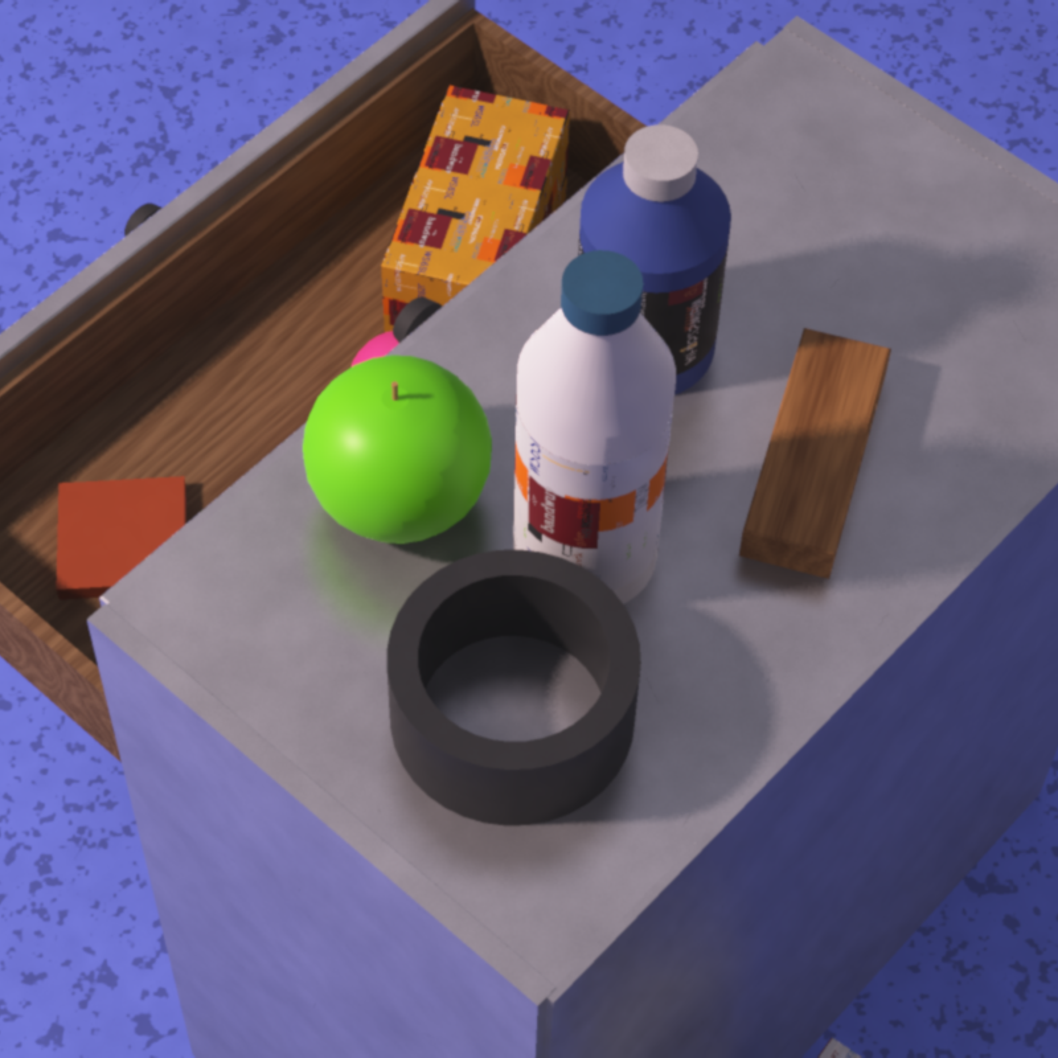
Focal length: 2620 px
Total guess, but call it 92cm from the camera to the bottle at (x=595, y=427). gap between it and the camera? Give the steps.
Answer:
True size: about 5.9 cm
Endpoints: (516, 417), (669, 432)
Size in the image = sqrt((669 - 516)^2 + (432 - 417)^2) = 154 px
Distance = focal length * true size / size in the image = 2620 * 5.9 / 154 = 100.4 cm
